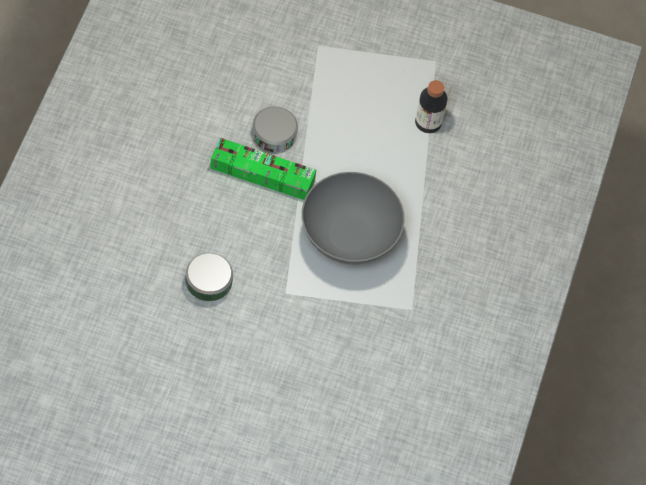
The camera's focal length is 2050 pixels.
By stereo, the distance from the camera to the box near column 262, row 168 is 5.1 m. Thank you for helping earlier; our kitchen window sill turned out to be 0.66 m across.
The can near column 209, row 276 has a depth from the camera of 4.95 m.
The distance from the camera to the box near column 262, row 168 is 5.1 m.
